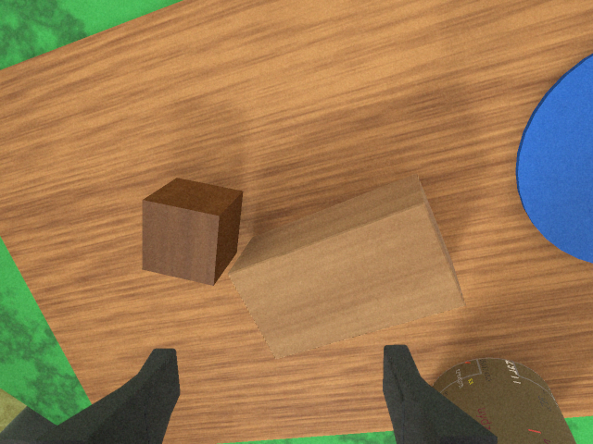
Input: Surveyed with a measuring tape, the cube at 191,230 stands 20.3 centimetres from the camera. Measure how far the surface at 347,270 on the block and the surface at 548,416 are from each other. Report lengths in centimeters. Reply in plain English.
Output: It comes to 11.6 centimetres.
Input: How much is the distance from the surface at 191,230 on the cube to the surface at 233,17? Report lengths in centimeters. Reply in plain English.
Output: I get 9.9 centimetres.
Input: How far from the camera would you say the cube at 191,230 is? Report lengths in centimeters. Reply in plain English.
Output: The answer is 20.3 centimetres.
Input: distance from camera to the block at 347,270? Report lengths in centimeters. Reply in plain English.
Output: The camera is 18.9 centimetres from the block at 347,270.
